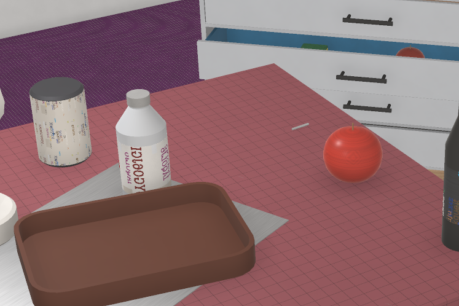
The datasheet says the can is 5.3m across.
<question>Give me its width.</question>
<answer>Roughly 0.07m. The 5.3m figure must have the wrong number or unit.</answer>
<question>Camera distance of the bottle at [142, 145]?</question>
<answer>Estimated at 1.57m.</answer>
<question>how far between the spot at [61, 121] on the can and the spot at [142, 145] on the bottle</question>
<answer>Estimated: 0.17m.</answer>
